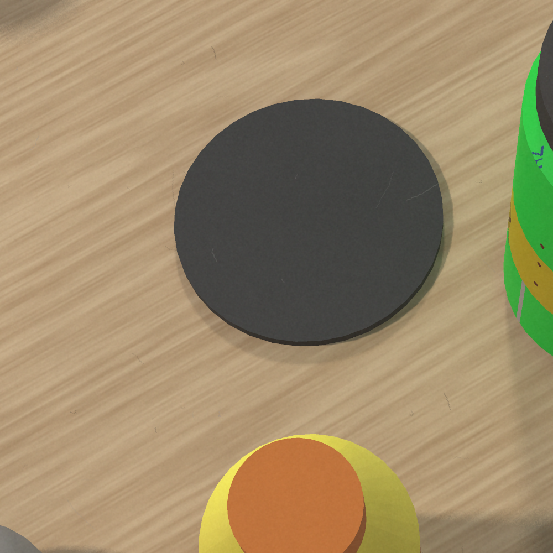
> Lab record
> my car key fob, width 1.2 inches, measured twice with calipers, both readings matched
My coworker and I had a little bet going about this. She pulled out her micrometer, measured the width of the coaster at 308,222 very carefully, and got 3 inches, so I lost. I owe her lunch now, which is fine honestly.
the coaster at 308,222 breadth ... 3 inches
